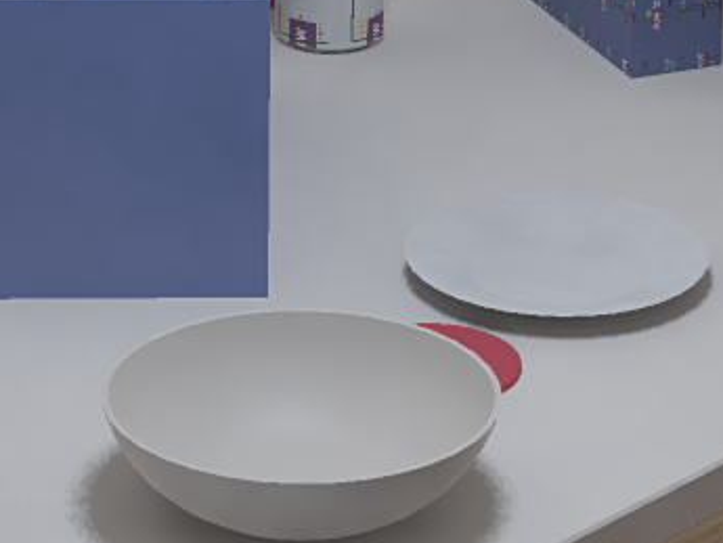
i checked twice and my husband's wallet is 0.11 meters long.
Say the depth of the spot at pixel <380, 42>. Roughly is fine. About 2.9 meters
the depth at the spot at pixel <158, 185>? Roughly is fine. About 2.6 meters
